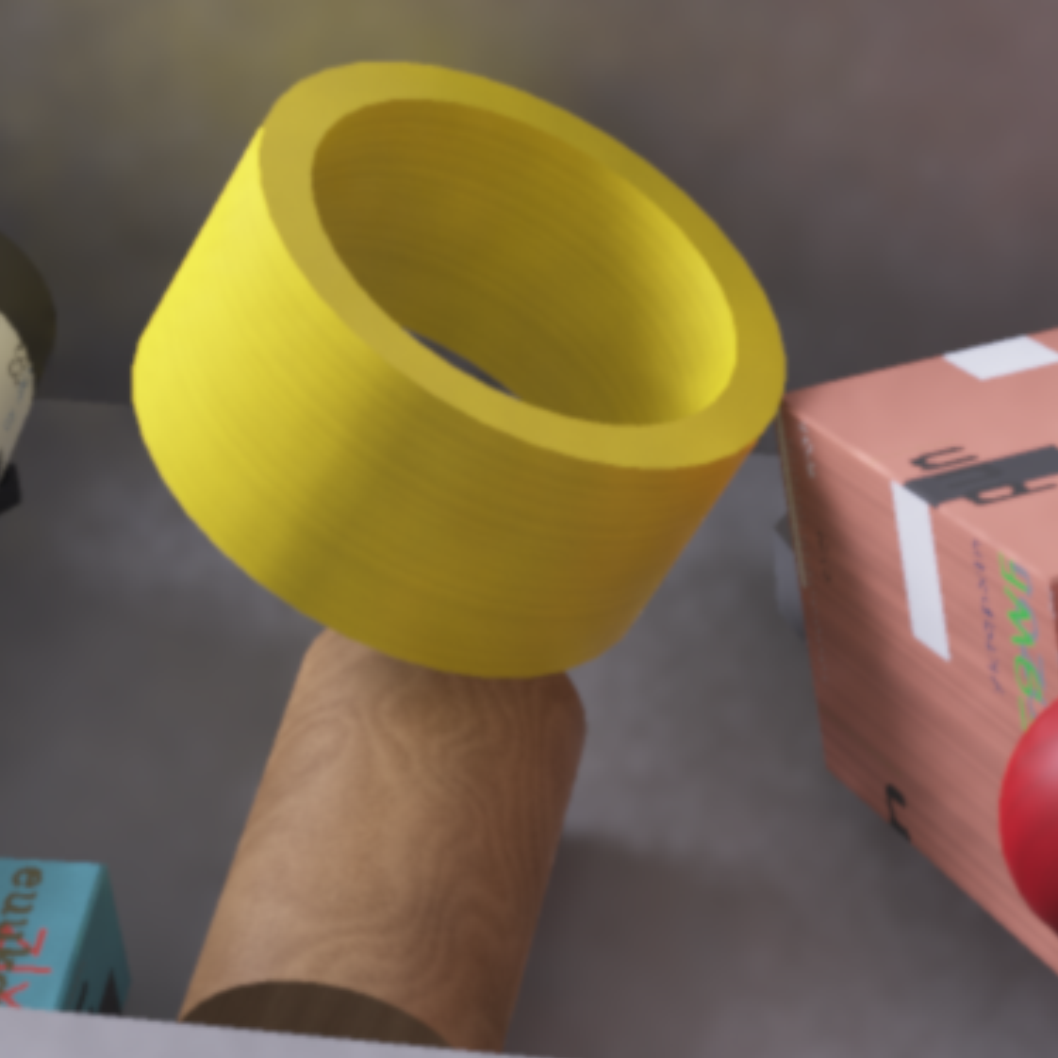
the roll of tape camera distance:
629 millimeters
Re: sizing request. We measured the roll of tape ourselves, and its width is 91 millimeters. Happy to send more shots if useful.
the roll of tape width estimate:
91 millimeters
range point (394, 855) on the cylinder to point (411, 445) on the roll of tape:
63 millimeters
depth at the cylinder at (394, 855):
632 millimeters
